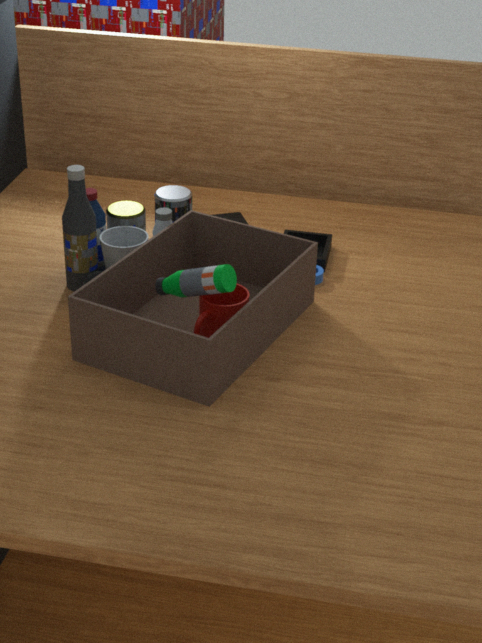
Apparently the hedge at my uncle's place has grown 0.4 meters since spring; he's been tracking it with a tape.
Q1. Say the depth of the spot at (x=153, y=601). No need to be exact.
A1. 2.5 meters.

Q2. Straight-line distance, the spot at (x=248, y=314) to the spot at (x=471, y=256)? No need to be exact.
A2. 0.6 meters.

